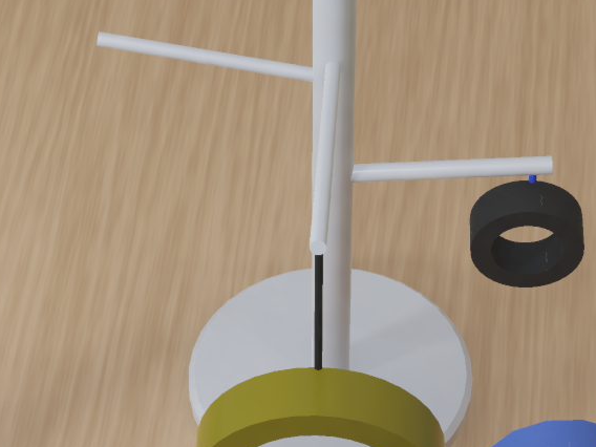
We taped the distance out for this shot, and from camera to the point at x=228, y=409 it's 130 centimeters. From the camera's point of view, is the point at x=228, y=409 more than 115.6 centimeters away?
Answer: yes
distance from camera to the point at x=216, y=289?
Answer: 165.8 centimeters
